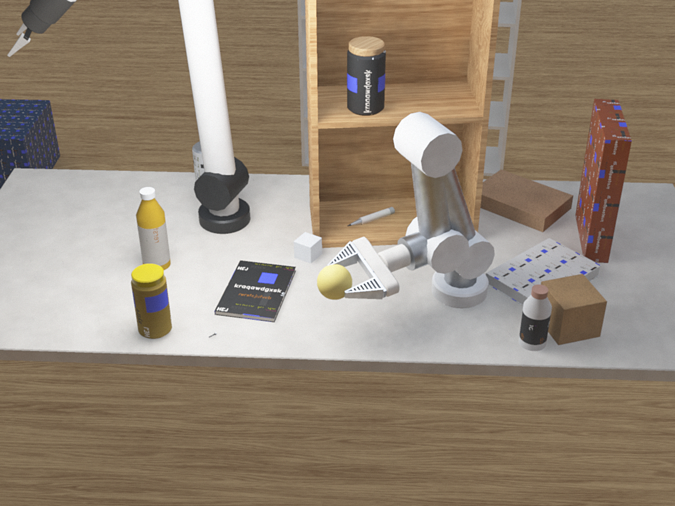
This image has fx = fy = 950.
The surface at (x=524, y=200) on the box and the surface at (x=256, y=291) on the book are 0.67 m apart.
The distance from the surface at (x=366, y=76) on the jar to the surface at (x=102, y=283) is 0.69 m.
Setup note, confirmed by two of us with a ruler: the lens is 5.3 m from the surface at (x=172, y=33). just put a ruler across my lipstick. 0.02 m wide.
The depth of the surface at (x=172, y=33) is 5.3 m.
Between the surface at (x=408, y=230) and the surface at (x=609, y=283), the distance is 0.46 m.
